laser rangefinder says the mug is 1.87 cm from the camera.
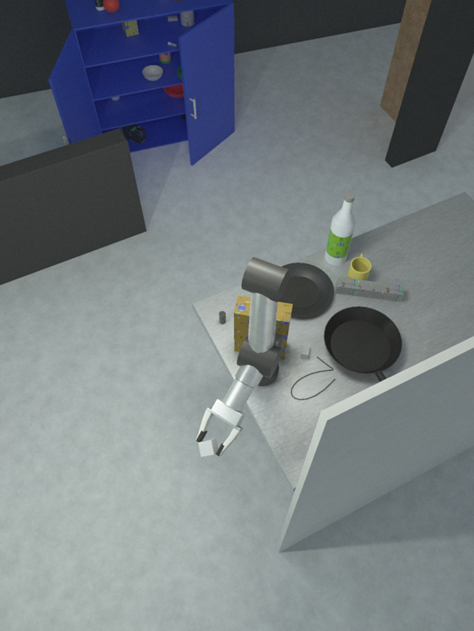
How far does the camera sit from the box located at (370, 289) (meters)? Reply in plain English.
1.8 m or so.
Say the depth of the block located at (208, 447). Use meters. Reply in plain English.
The depth is 1.34 m.
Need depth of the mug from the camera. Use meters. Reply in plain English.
Roughly 1.87 m. The 1.87 cm figure must have the wrong number or unit.
